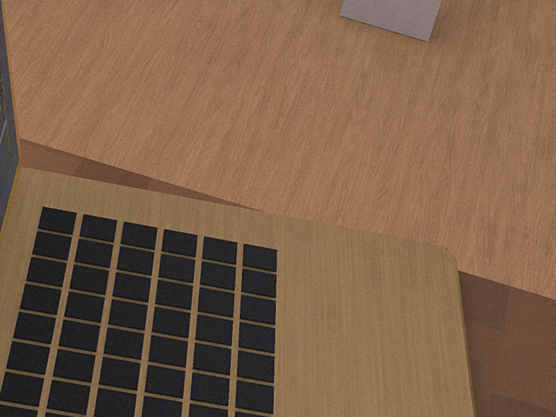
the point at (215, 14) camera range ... 2351 millimetres
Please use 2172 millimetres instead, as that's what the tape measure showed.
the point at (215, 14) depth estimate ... 2172 millimetres
